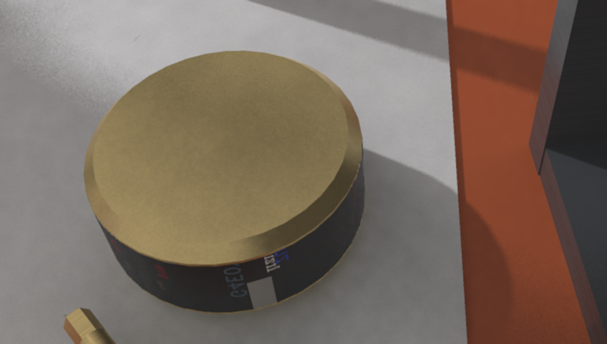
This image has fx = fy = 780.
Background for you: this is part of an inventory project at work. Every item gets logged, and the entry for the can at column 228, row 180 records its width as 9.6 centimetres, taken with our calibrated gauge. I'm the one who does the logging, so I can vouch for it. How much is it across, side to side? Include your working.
Actual size = 9.6 cm, as given
No estimate is needed, so the answer is 9.6 cm.
